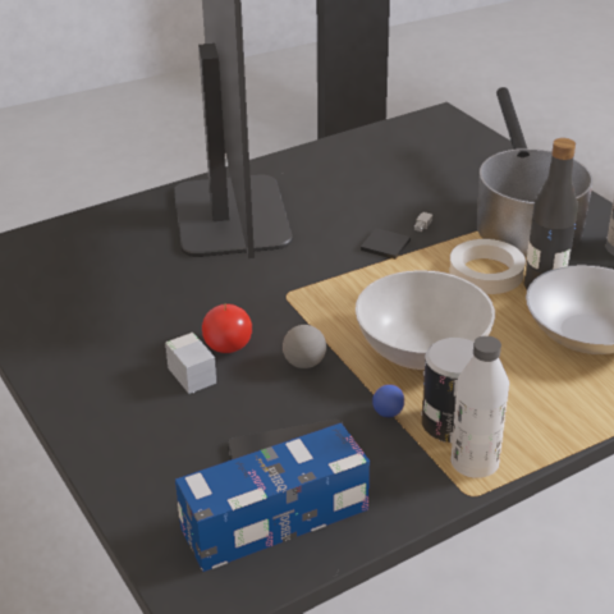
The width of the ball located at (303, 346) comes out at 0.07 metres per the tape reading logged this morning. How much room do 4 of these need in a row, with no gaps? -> 0.28 metres
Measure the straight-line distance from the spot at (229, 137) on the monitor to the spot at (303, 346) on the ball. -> 0.43 metres
